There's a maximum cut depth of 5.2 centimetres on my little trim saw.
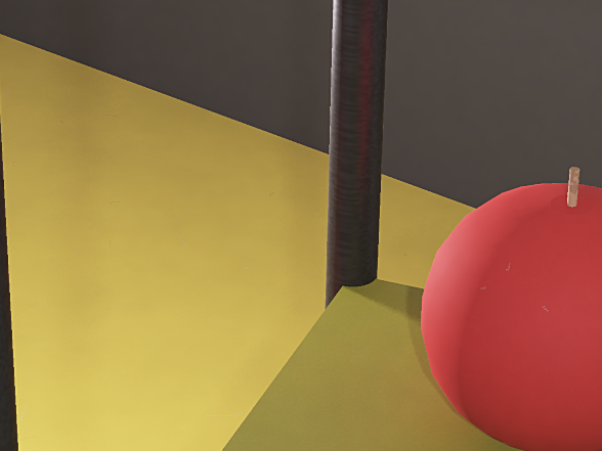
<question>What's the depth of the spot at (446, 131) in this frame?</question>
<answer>132.6 centimetres</answer>
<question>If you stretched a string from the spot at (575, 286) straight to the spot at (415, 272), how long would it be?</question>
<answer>71.5 centimetres</answer>
